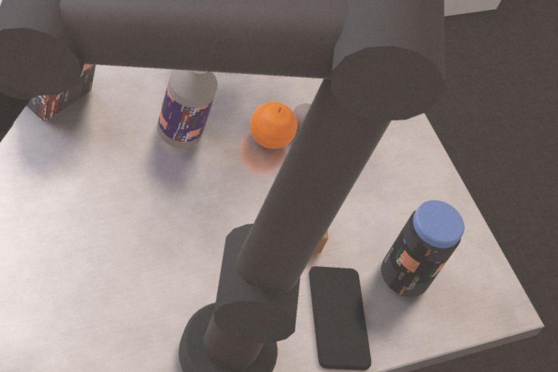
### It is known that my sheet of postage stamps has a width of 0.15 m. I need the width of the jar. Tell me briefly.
I'd estimate 0.07 m.

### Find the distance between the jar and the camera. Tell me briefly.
Depth: 1.36 m.

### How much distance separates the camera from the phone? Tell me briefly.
Depth: 1.4 m.

